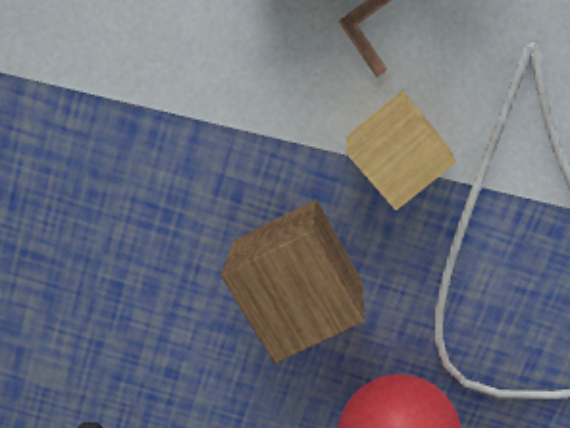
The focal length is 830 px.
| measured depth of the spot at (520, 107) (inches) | 16.2 |
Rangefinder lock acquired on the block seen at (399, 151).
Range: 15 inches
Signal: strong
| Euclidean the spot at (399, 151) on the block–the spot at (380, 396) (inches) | 5 |
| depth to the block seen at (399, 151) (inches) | 15 |
